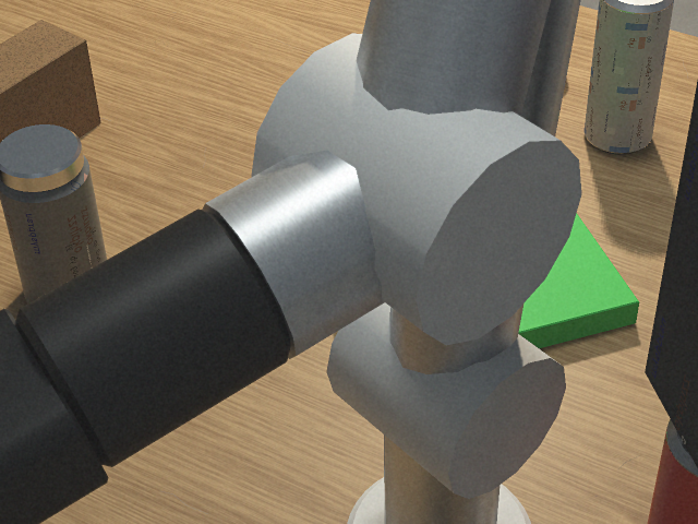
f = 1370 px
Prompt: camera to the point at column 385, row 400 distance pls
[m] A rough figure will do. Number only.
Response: 0.65

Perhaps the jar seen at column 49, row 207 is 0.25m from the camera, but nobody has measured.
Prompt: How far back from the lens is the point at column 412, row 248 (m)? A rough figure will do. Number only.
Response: 0.44

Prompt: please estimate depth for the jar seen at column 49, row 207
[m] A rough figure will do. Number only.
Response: 0.87

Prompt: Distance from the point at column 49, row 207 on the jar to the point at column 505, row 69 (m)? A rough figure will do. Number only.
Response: 0.48

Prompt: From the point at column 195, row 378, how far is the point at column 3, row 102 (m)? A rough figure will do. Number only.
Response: 0.63

